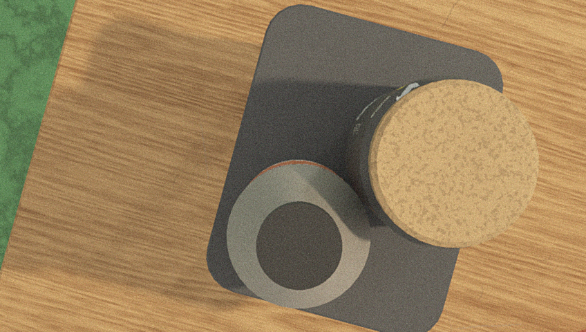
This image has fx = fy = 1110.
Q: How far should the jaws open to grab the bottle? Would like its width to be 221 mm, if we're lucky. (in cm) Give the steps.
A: Distance ≈ 41.9 cm
Edges: (243, 190), (353, 282)
Apparent size = √((353 - 243)² + (282 - 190)²) = 143 px
Actual size = distance × apparent size / focal length = 41.9 × 143 / 1110 = 5.4 cm
